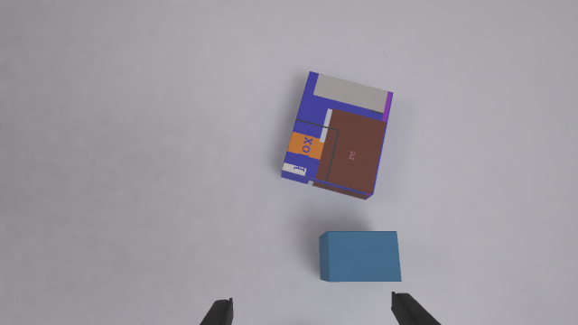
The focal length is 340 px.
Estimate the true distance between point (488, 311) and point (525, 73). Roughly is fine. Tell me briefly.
Somewhere around 22 cm.
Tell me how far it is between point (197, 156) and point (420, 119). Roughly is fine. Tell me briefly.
They're about 20 cm apart.
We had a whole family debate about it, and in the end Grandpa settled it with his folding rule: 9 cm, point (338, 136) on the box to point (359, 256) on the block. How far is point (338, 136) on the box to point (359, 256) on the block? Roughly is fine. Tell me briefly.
You said it's 9 cm.
